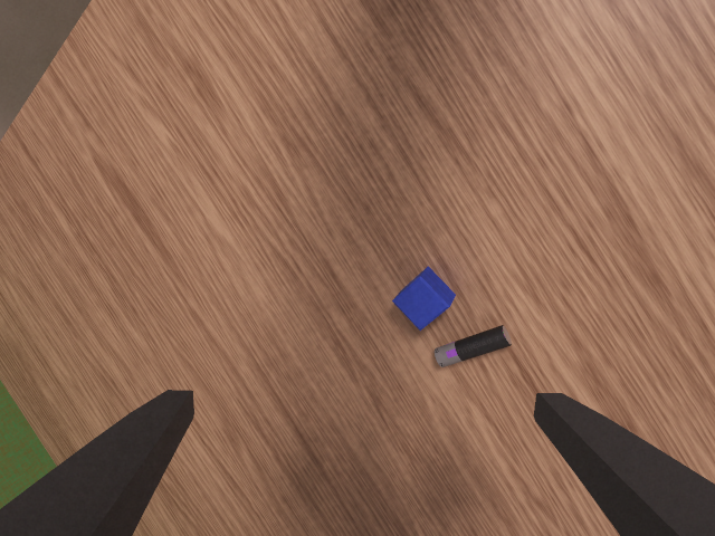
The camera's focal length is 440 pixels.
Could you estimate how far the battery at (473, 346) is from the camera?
299 mm
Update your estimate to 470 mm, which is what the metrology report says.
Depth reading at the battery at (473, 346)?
470 mm
